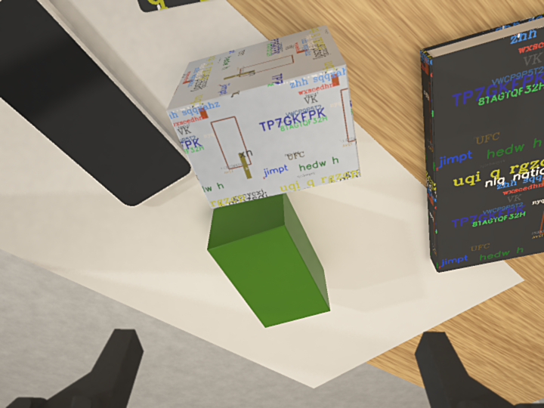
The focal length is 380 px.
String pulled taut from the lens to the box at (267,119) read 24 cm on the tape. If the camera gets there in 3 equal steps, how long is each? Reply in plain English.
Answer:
That comes to 8 cm.
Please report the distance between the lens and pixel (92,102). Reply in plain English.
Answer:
The distance from the camera to pixel (92,102) is 31.9 cm.
